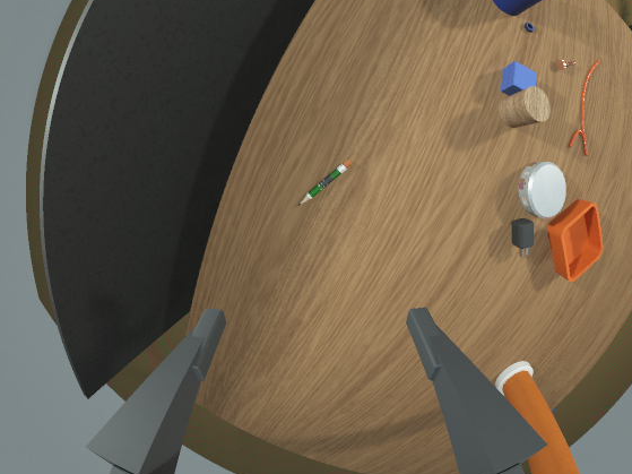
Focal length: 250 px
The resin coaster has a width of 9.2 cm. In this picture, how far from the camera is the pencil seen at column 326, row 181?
That's 34.1 cm.
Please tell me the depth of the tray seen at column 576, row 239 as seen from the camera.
Roughly 28 cm from the viewpoint.
